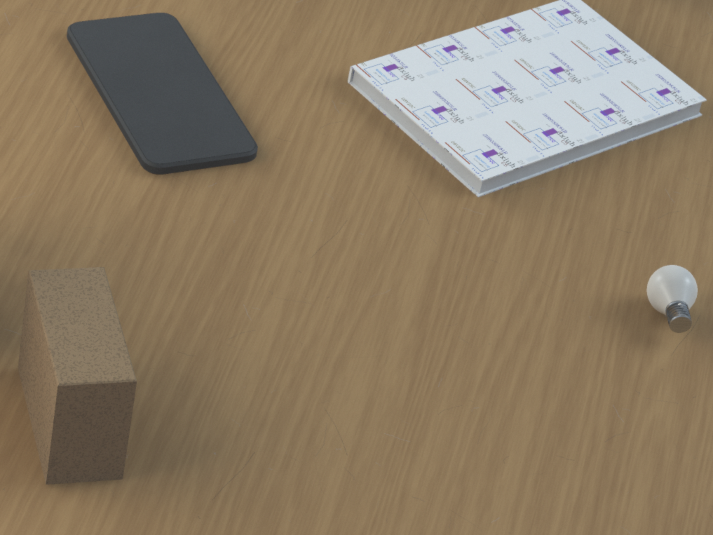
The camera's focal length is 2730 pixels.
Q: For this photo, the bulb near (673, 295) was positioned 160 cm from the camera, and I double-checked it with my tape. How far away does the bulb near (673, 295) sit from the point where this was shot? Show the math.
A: Depth ≈ 160.0 cm (as stated)
Answer: 160.0 cm
